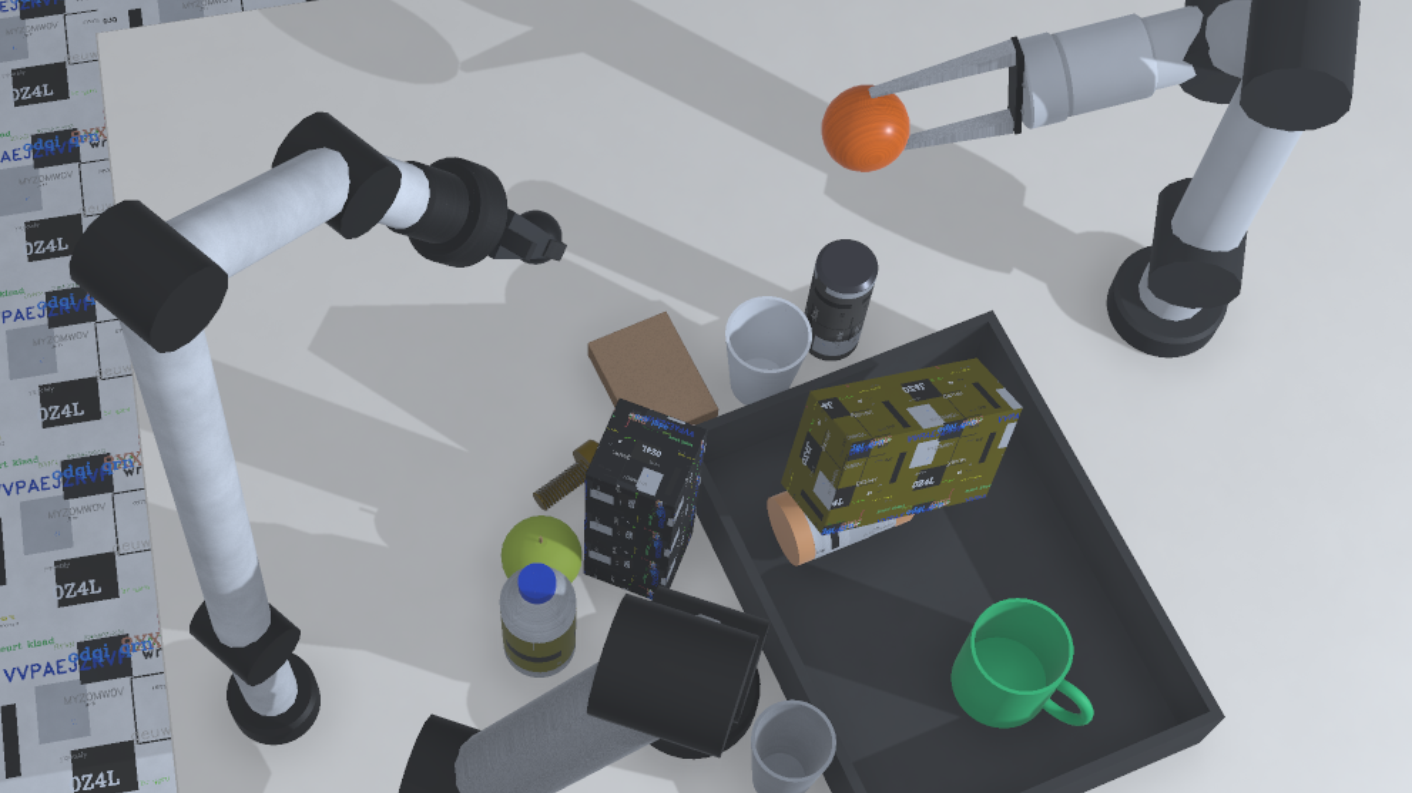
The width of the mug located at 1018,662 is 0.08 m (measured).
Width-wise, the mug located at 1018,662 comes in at 0.08 m.
